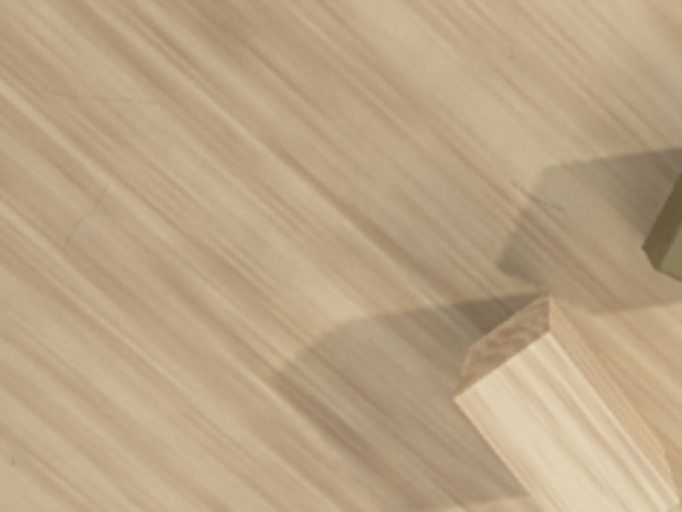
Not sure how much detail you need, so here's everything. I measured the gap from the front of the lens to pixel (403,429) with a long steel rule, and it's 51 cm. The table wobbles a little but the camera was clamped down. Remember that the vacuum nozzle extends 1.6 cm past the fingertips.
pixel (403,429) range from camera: 51 cm.
